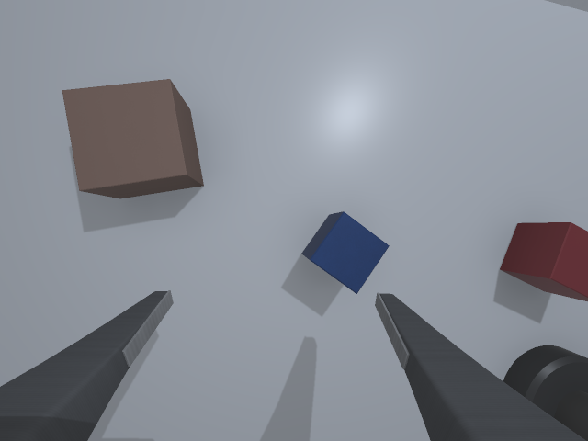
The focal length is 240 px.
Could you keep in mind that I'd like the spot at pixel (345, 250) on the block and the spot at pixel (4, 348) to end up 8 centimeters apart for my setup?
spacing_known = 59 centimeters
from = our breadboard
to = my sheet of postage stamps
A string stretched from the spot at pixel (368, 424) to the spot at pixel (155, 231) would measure 22 centimeters.
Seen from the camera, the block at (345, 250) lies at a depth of 15 centimeters.
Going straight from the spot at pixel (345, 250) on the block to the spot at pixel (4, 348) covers 24 centimeters.
